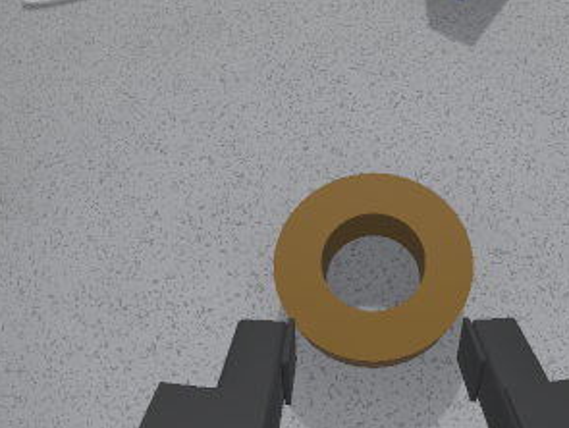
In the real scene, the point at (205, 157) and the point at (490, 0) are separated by 16 cm, point to point.
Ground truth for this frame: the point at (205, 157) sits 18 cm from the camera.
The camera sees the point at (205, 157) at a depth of 18 cm.
